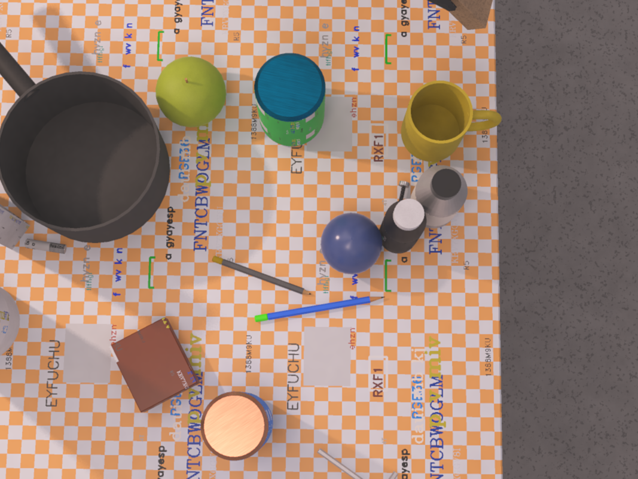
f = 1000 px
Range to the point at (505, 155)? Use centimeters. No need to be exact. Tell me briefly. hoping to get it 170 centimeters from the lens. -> 191 centimeters.
